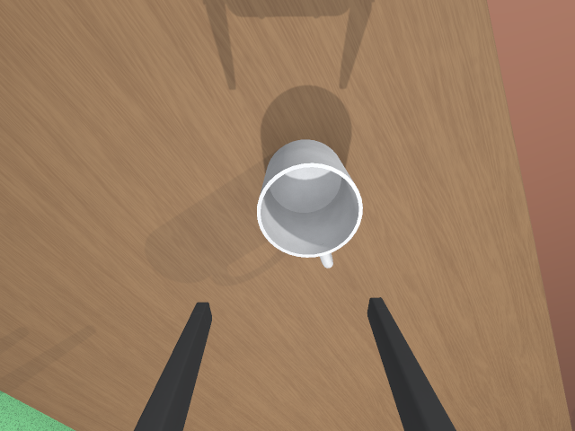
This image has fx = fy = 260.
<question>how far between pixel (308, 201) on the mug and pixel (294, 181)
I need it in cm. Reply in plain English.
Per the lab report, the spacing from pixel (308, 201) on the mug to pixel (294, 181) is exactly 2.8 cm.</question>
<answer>2.8 cm</answer>
